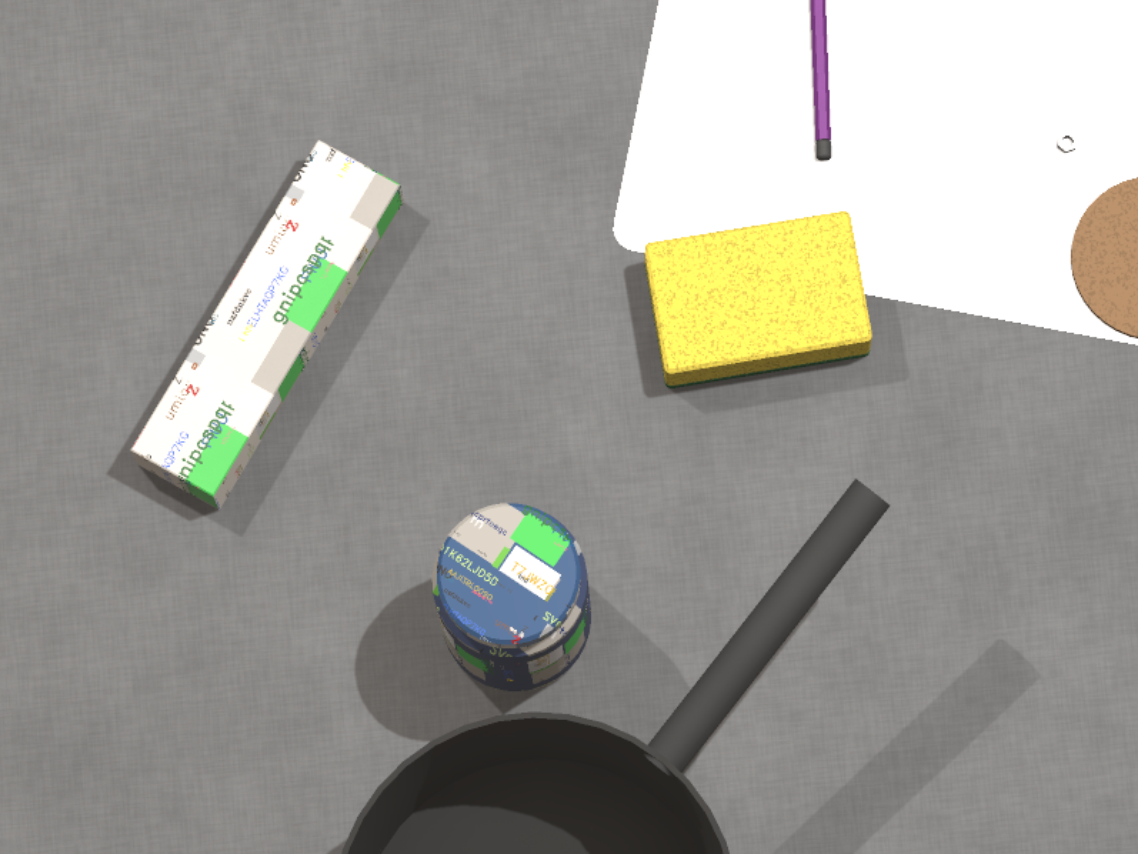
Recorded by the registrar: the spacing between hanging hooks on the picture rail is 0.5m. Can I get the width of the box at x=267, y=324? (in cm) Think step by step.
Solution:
Distance ≈ 277.2 cm
Edge pixels: (223, 297), (313, 351)
Size in the image = √((313 − 223)² + (351 − 297)²) = 105 px
Focal length ≈ 5340 px
Actual size = distance × size in the image / focal length = 277.2 × 105 / 5340 = 5.5 cm
